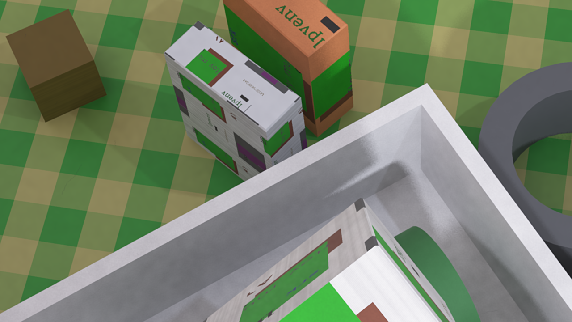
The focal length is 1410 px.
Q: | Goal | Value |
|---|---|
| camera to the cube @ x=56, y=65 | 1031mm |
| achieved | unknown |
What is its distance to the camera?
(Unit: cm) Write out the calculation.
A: Real size ≈ 5.5 cm
Edge pixels: (37, 22), (77, 108)
Size in pixels = √((77 - 37)² + (108 - 22)²) = 95 px
Depth = focal length × real size / size in pixels = 1410 × 5.5 / 95 = 81.6 cm
